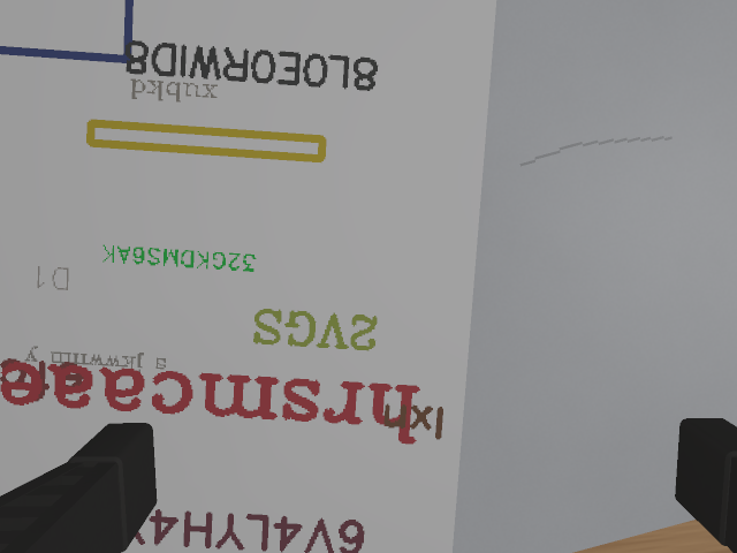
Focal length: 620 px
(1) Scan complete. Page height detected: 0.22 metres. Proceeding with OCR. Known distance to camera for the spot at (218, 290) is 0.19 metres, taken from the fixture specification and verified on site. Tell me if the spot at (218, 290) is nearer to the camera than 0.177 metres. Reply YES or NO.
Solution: NO.
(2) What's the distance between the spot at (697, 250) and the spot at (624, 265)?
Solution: It comes to 0.023 metres.
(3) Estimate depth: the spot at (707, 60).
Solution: Depth: 0.187 metres.
